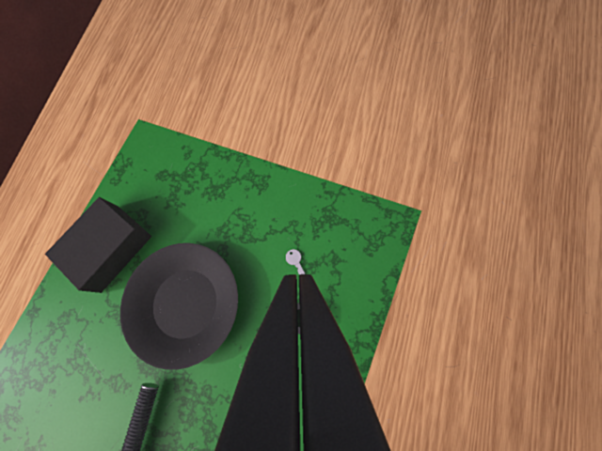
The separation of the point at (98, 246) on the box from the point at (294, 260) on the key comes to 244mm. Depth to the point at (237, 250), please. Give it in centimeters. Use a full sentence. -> Seen from the camera, the point at (237, 250) lies at a depth of 40.7 cm.
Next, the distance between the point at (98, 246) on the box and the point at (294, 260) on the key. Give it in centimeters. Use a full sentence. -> The segment joining the point at (98, 246) on the box and the point at (294, 260) on the key has a length of 24.4 cm.
